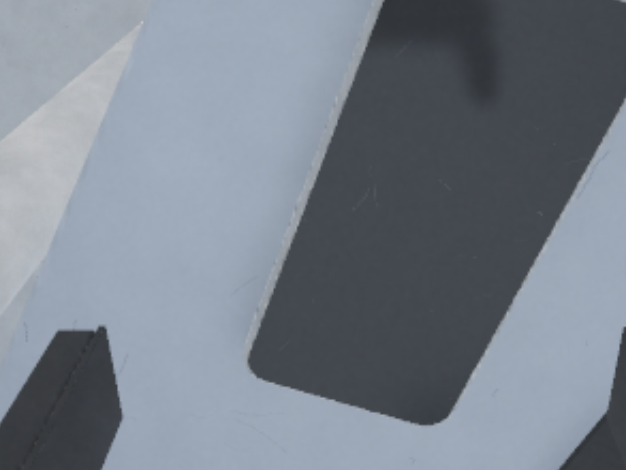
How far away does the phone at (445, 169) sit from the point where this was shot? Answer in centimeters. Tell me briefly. Looks like 19.7 cm.
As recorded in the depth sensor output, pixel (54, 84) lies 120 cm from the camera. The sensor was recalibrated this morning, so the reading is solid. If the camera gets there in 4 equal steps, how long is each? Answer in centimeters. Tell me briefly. It works out to 30 cm.
